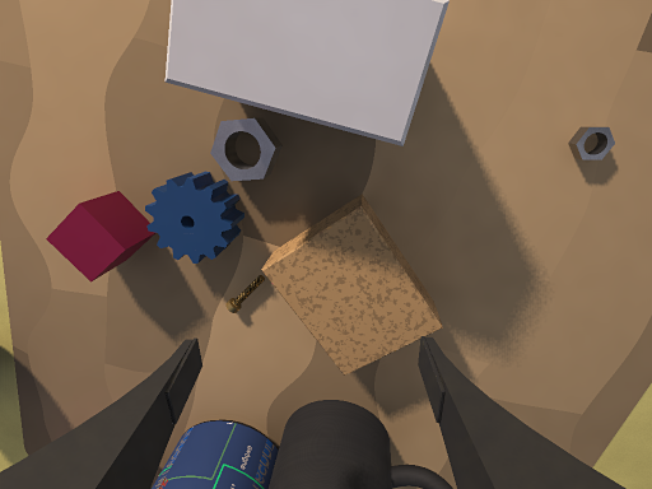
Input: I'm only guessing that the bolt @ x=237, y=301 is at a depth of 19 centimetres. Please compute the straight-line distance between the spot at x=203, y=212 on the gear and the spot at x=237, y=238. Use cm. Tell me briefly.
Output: roughly 2.8 cm
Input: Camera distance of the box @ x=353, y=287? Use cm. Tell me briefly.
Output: 16.1 cm, roughly.
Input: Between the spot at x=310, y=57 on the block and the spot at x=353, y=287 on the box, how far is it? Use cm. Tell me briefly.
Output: The distance is about 9.5 cm.
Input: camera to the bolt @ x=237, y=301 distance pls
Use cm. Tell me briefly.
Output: Roughly 19.4 cm.
